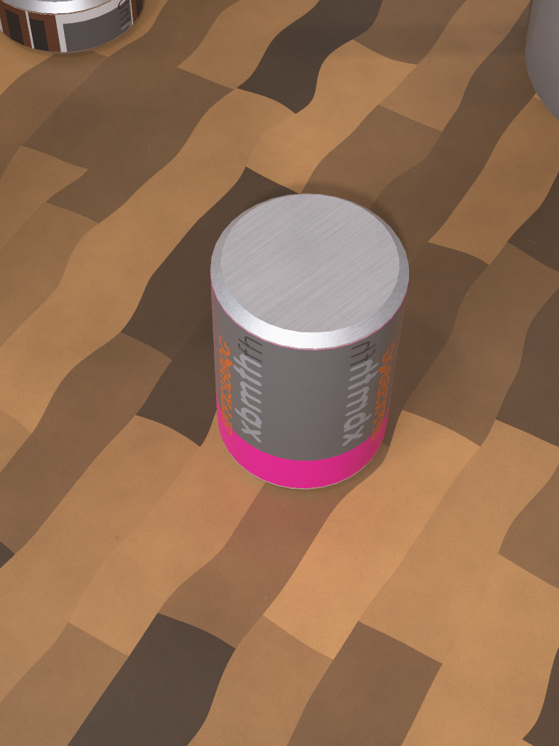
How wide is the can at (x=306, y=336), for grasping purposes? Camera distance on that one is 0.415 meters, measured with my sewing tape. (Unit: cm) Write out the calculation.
Depth ≈ 41.5 cm (your figure)
Endpoints: (213, 341), (399, 341)
Span in the image = 399 − 213 = 186 px
Focal length ≈ 1290 px
Actual span = depth × span in the image / focal length = 41.5 × 186 / 1290 = 6.0 cm
